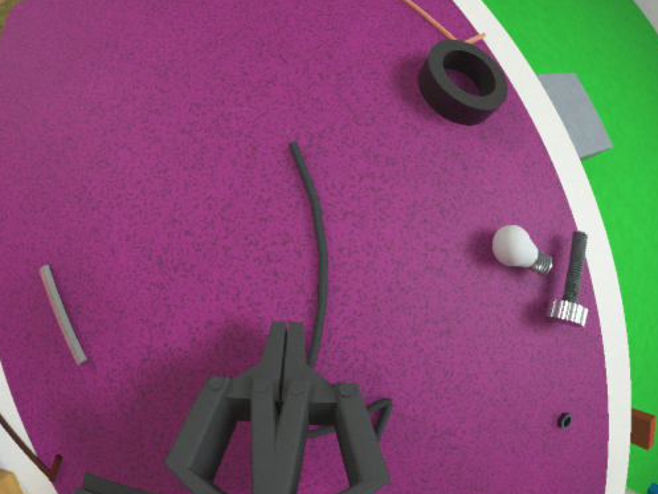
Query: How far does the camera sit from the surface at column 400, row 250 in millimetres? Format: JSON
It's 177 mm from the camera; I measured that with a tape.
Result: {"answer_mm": 177}
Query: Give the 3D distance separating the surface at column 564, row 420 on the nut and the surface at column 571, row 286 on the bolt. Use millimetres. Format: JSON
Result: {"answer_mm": 99}
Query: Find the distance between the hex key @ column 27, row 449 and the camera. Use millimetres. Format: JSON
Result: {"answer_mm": 135}
